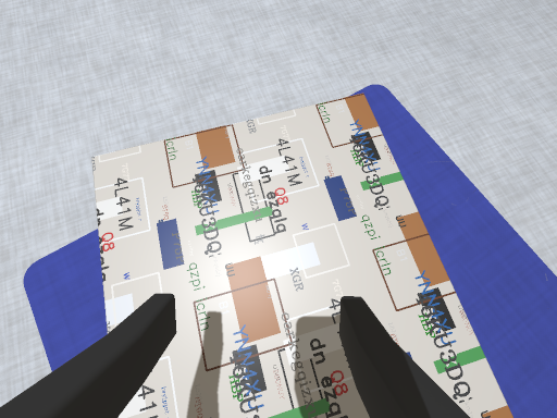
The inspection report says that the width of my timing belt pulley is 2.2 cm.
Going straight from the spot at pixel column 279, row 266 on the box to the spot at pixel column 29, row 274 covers 23.1 cm.
